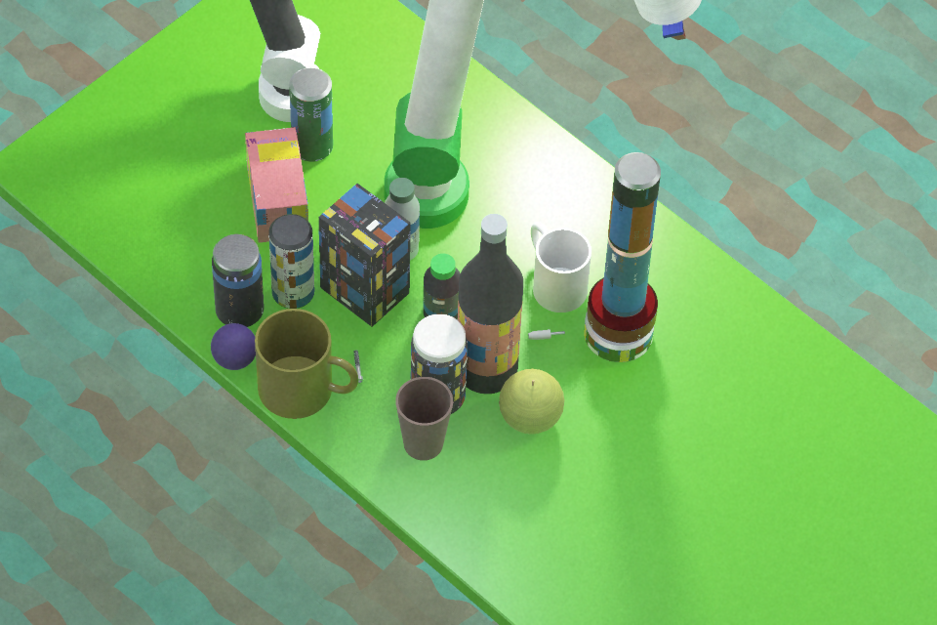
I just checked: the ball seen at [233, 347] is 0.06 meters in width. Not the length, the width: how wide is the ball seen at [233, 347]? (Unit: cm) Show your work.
Actual size ~ 6.0 cm (your figure)
No estimate is needed, so the answer is 6.0 cm.
